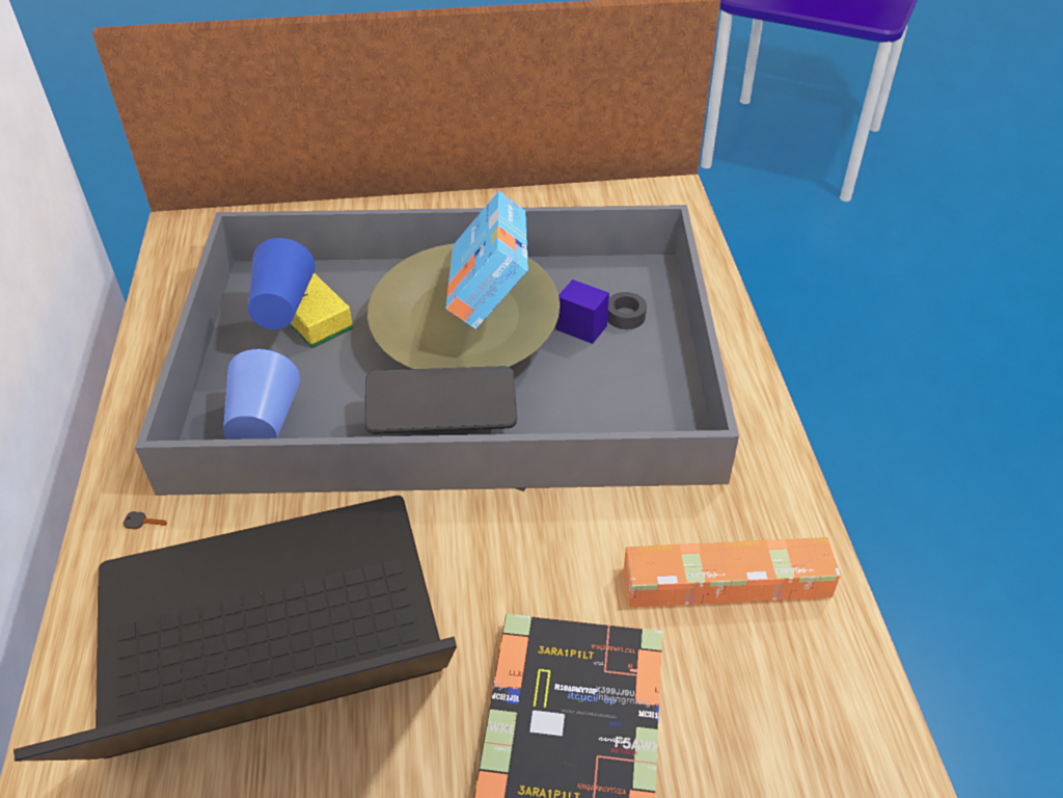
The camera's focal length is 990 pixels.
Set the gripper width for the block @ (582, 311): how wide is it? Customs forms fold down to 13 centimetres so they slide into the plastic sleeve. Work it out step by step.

Depth ~ 117.7 cm
Edge pixels: (560, 303), (607, 320)
Span in pixels = sqrt((607 - 560)**2 + (320 - 303)**2) = 50 px
True span = depth * span in pixels / focal length = 117.7 * 50 / 990 = 5.9 cm
